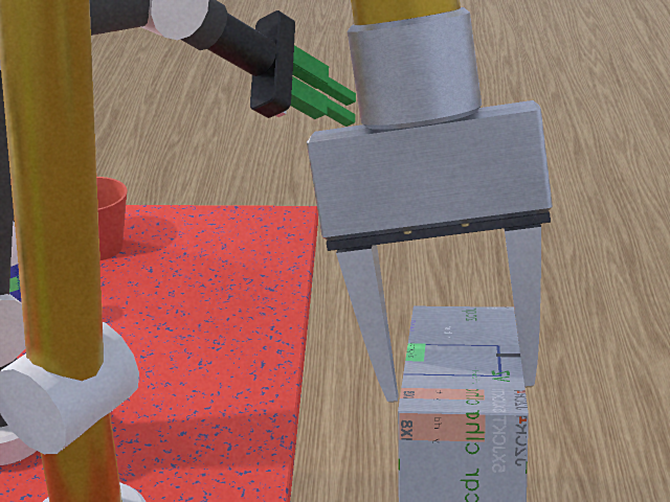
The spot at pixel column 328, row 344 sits 2.91 m from the camera.
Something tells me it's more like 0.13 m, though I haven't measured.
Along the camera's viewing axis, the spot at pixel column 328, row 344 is 2.91 m out.
